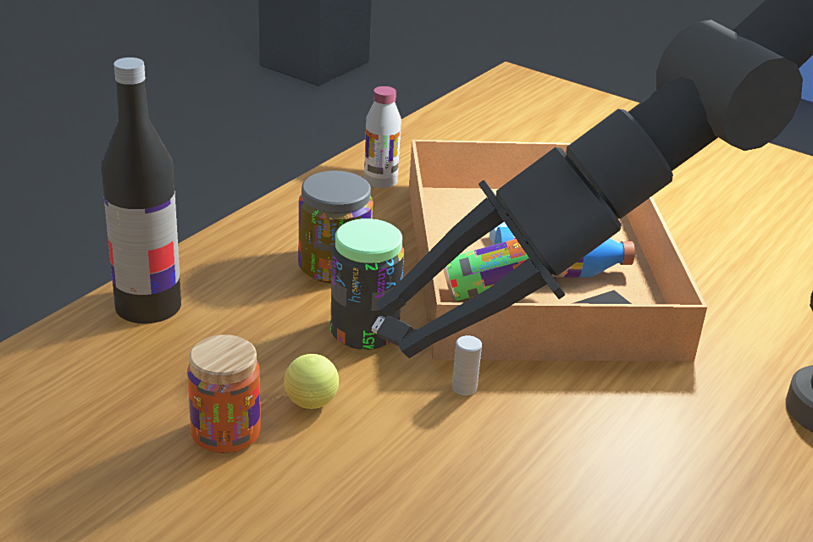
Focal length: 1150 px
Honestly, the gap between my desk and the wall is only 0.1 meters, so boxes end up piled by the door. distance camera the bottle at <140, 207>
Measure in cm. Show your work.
Real size ≈ 7.5 cm
Edge pixels: (103, 193), (174, 187)
Size in pixels = √((174 - 103)² + (193 - 187)²) = 71 px
Depth = focal length × real size / size in pixels = 1150 × 7.5 / 71 = 121.5 cm
